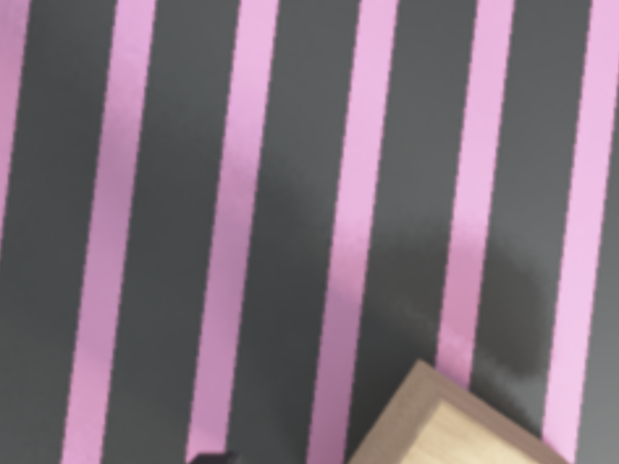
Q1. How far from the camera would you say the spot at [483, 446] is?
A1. approximately 155 millimeters

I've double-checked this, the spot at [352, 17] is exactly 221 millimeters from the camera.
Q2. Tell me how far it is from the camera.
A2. 221 millimeters

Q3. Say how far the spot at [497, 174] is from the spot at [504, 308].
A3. approximately 45 millimeters

